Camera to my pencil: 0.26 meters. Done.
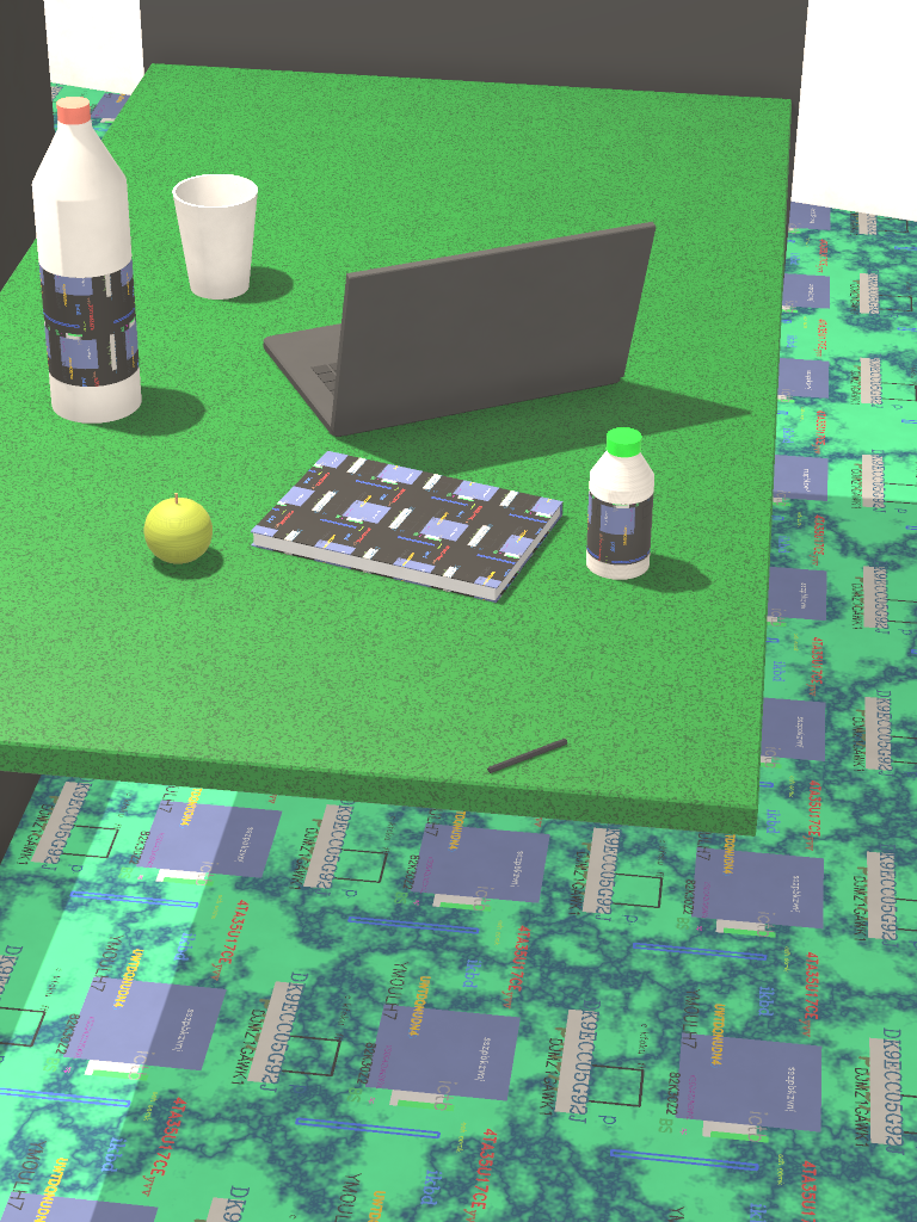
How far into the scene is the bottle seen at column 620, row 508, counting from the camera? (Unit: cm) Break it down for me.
Actual span ≈ 13.6 cm
Endpoints: (617, 579), (624, 428)
Span in the image = √((624 − 617)² + (579 − 428)²) = 151 px
Focal length ≈ 2470 px
Distance from the camera = focal length × actual span / span in the image = 2470 × 13.6 / 151 = 222.5 cm
